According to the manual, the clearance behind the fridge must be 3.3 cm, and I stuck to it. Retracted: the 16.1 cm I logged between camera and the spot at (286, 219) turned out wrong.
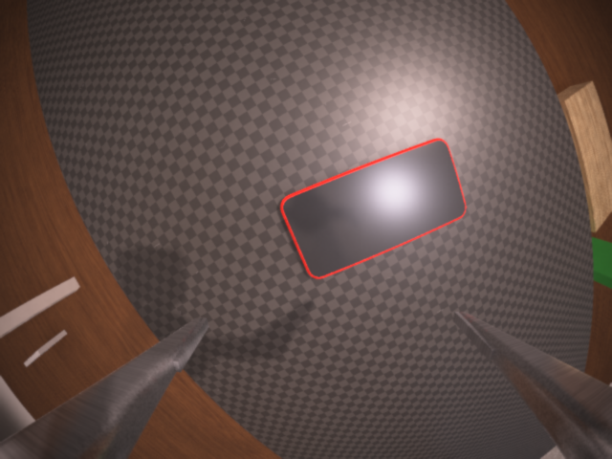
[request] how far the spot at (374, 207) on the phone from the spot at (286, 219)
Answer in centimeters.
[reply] About 6.7 cm.
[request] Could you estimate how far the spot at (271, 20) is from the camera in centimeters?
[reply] About 17.7 cm.
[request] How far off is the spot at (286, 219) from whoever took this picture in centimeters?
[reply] About 20.1 cm.
